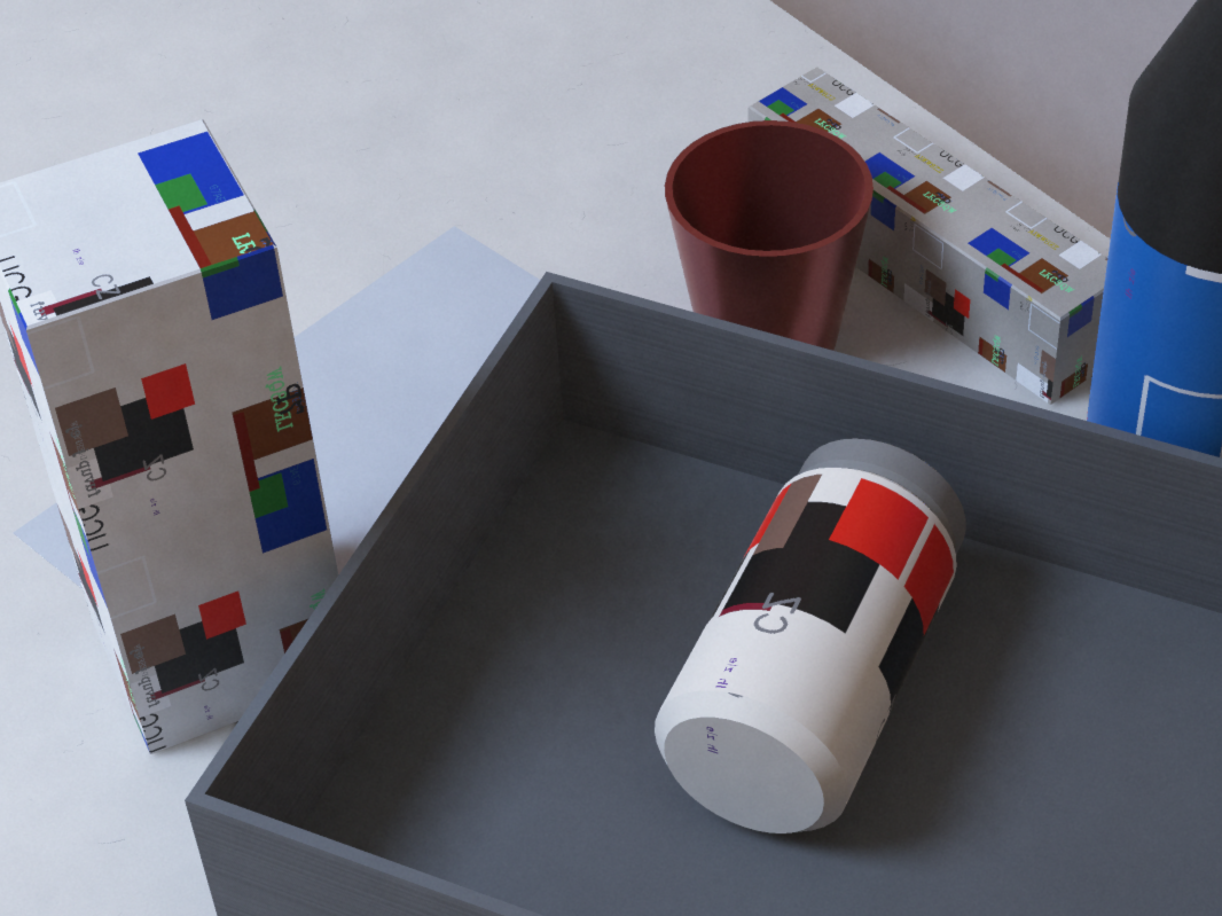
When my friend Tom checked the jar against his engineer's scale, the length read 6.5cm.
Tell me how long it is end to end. Along its longest axis, the jar measures 6.5cm.
